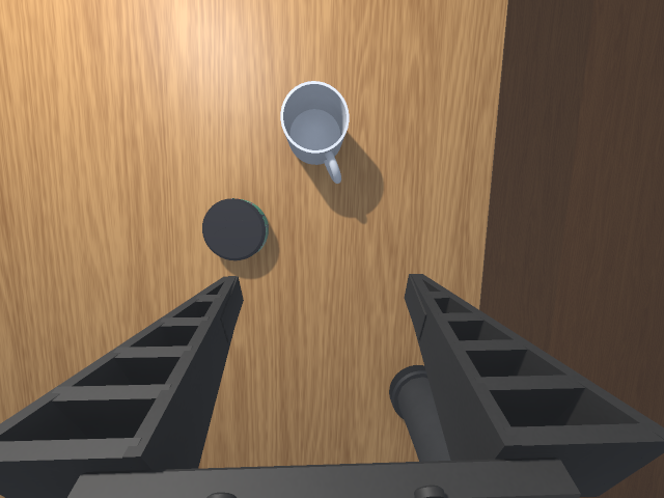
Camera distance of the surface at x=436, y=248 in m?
0.438 meters
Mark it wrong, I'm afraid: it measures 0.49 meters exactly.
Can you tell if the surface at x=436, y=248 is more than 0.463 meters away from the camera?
Yes
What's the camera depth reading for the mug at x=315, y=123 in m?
0.448 meters
